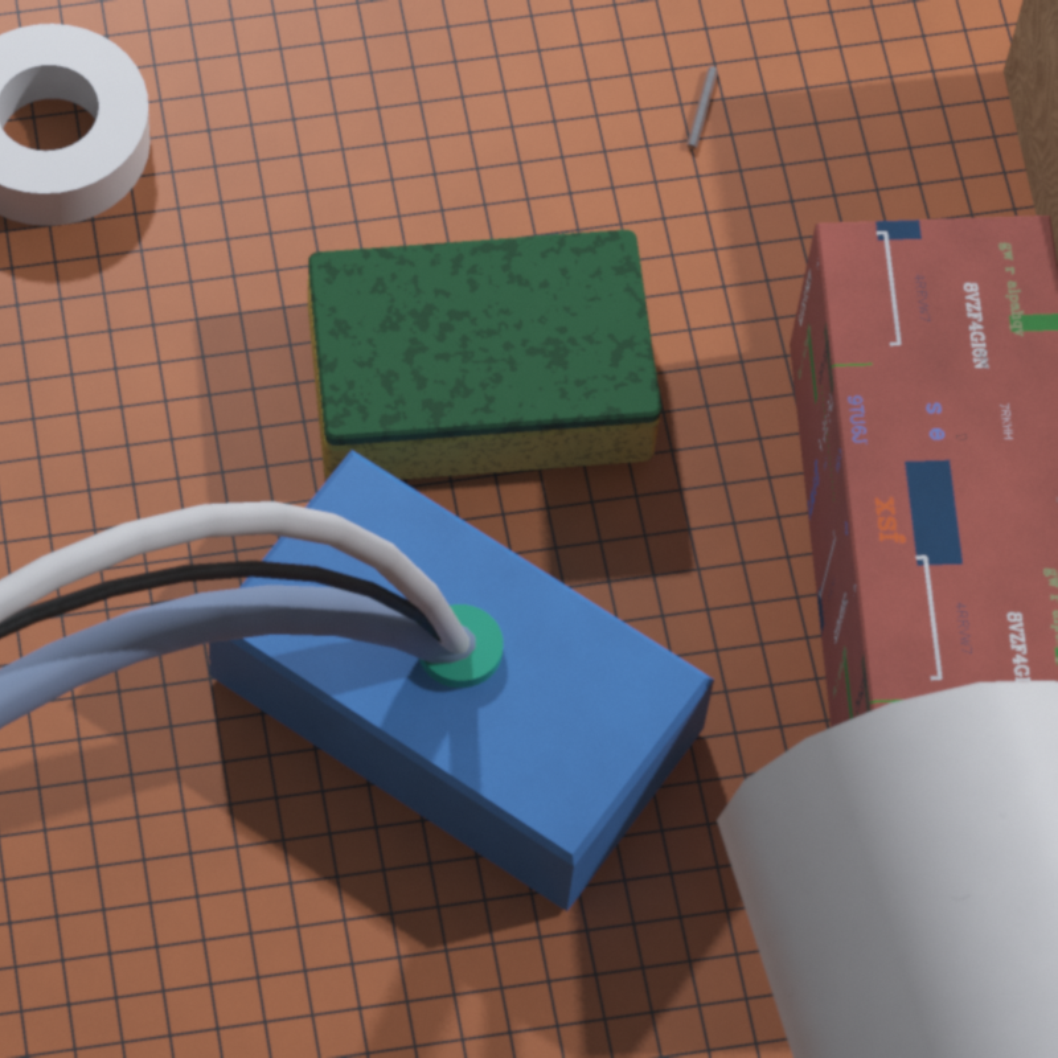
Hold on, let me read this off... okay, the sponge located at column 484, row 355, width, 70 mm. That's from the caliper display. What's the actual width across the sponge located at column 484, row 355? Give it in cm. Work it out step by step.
Physical span = 7.0 cm (your figure)
No estimate is needed, so the answer is 7.0 cm.
